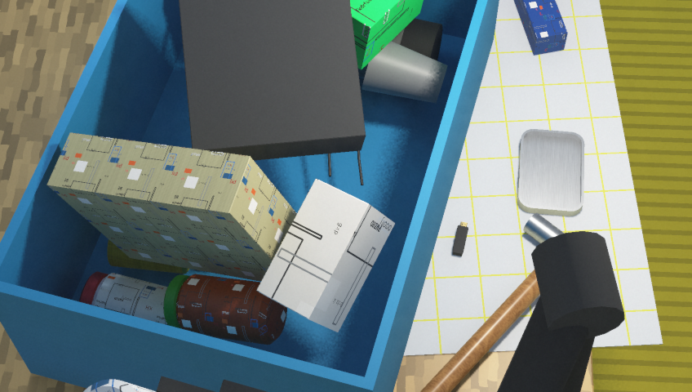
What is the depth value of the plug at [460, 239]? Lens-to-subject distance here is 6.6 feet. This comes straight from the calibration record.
6.6 feet
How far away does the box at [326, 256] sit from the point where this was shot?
5.5 feet
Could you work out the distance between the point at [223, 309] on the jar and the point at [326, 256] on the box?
0.6 feet
